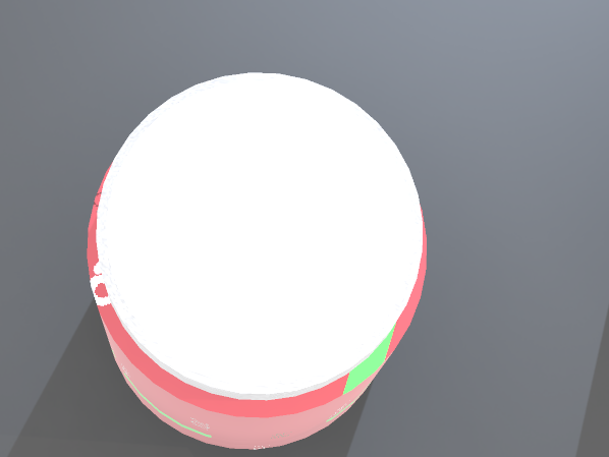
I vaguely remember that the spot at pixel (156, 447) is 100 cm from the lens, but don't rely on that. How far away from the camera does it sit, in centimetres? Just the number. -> 48.3
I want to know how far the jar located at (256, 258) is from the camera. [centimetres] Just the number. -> 38.7
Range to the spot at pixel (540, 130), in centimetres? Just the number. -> 50
